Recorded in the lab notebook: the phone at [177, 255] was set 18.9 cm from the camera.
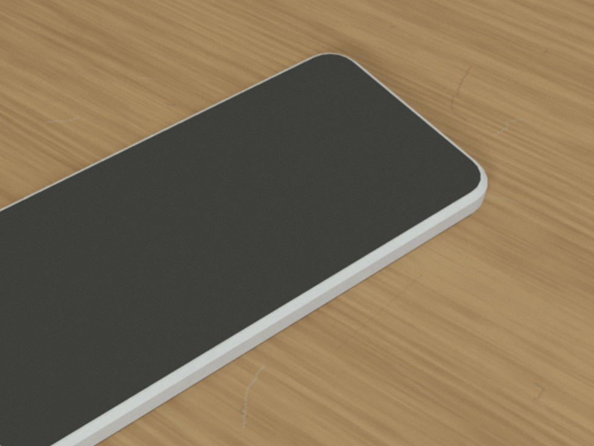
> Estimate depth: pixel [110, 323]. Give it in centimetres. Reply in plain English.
That's 17.8 cm.
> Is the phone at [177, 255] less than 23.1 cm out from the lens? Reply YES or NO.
YES
